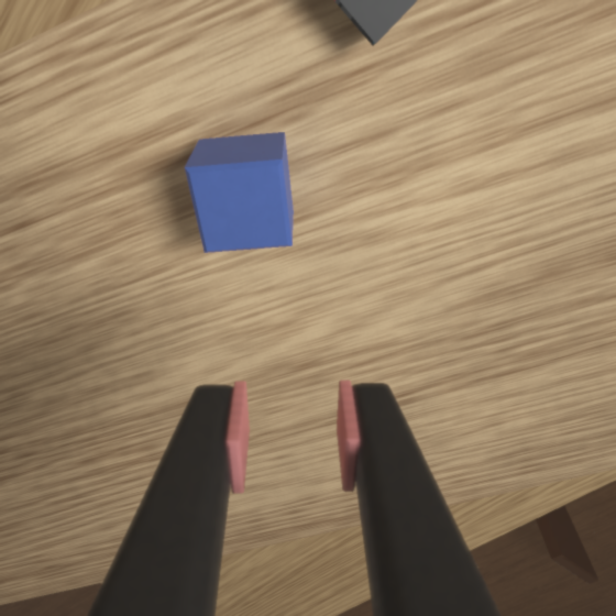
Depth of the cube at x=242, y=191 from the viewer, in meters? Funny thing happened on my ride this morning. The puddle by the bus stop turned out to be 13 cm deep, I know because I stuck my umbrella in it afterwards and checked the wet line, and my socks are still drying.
Close to 0.151m.
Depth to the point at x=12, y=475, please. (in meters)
Around 0.274m.
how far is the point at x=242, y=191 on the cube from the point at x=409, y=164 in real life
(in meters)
It comes to 0.061m.
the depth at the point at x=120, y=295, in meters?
Somewhere near 0.207m.
